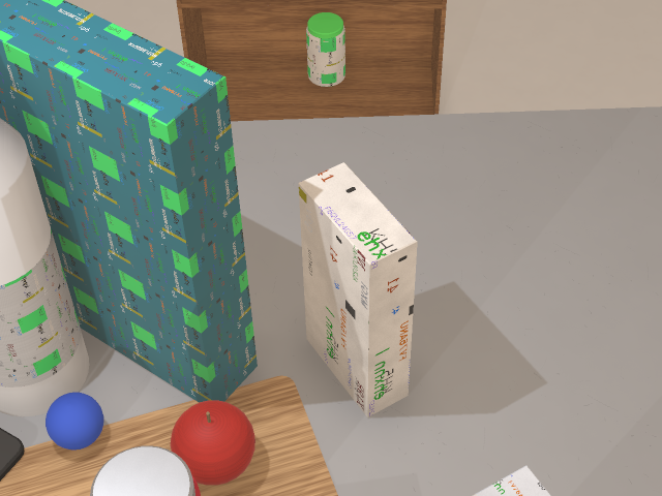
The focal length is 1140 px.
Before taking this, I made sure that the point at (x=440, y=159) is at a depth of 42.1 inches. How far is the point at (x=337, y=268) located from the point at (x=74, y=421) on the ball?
Approx. 8.9 inches
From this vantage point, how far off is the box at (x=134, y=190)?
Approx. 28.9 inches
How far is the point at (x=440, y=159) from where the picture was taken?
42.1 inches
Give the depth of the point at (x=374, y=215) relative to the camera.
Approx. 30.4 inches
